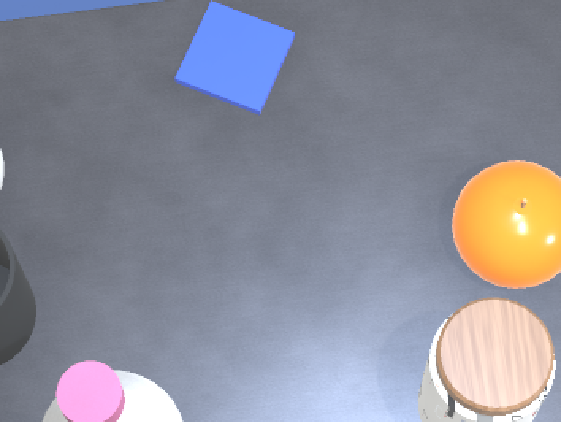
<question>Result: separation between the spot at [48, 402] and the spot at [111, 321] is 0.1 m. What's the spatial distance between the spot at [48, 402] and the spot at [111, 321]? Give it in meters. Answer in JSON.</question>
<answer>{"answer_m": 0.1}</answer>
